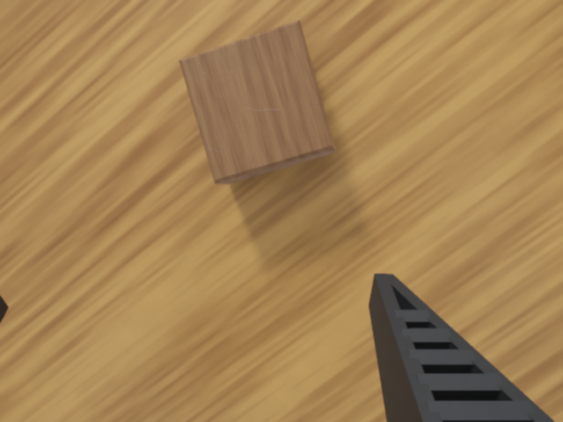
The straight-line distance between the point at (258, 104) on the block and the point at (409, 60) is 0.06 m.
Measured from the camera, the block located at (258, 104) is 0.128 m away.
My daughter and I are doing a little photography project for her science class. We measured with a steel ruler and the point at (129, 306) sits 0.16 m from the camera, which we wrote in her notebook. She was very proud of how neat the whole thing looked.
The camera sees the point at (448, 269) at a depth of 0.147 m.
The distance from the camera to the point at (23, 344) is 0.166 m.
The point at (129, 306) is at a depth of 0.16 m.
